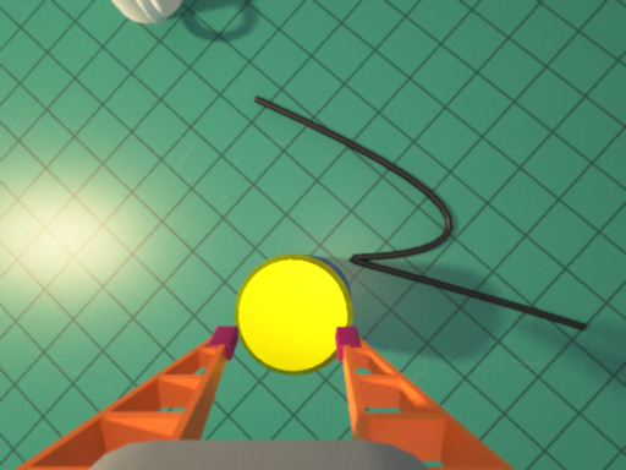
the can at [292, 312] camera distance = 9 inches
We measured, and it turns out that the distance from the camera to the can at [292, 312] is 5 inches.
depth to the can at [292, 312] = 5 inches
